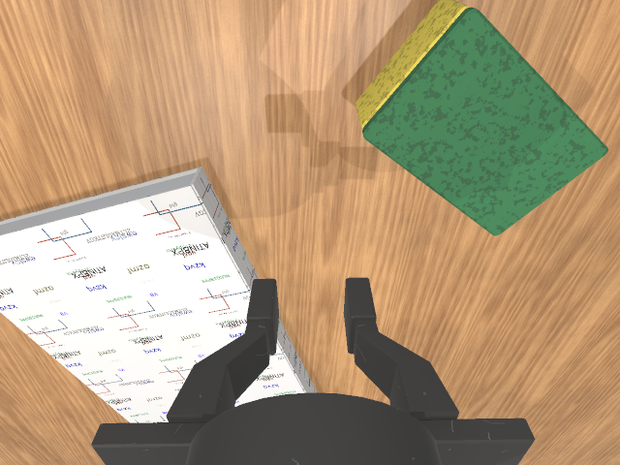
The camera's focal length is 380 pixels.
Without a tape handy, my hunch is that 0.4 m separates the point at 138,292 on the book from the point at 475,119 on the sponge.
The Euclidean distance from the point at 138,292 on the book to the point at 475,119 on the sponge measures 0.205 m.
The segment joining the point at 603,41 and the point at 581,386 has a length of 0.292 m.
